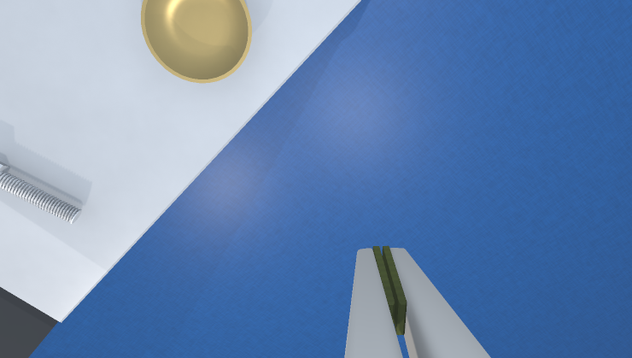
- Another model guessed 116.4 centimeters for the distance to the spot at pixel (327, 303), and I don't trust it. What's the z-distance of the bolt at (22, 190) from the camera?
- In camera coordinates, the bolt at (22, 190) has a depth of 35.7 centimeters.
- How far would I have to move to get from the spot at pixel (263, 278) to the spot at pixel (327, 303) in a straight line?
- Measured in 3D, the distance from the spot at pixel (263, 278) to the spot at pixel (327, 303) is 28 centimeters.
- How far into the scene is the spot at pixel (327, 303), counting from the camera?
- The spot at pixel (327, 303) has a depth from the camera of 156.6 centimeters.
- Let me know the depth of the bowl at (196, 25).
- Along the camera's viewing axis, the bowl at (196, 25) is 31.7 centimeters out.
